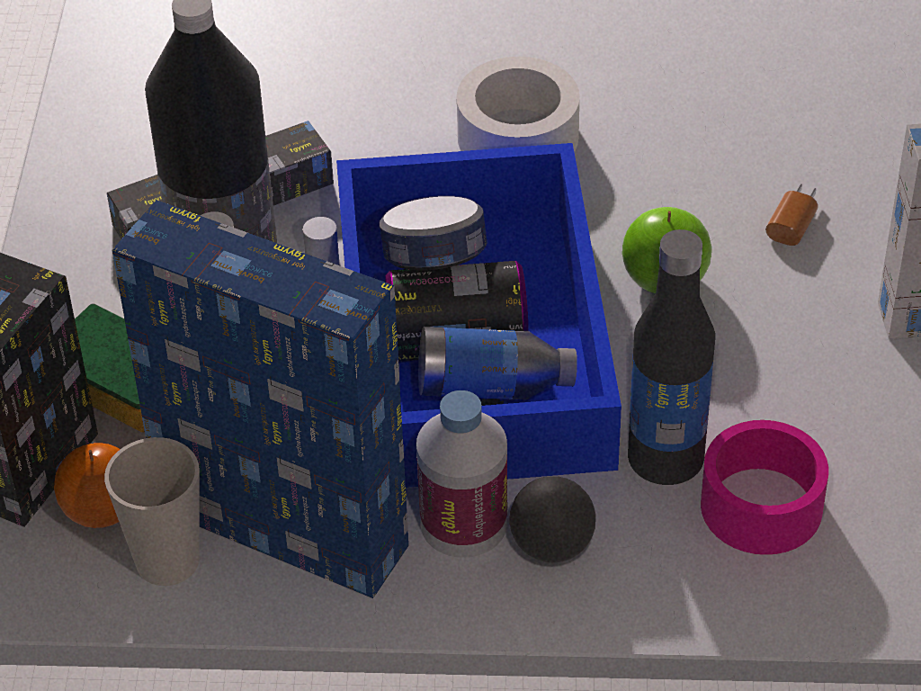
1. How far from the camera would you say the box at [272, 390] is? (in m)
1.58 metres
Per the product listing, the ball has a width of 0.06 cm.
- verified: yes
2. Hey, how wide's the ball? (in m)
About 0.06 metres, going by the photo. Is 0.06 cm a typo?
